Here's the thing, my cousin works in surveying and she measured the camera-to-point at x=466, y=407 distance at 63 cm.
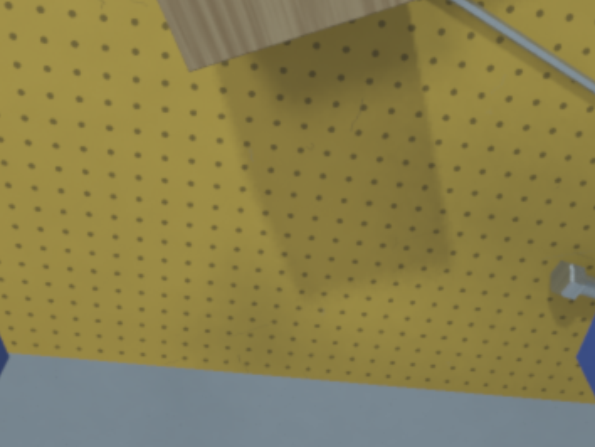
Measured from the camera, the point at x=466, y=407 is 63 cm away.
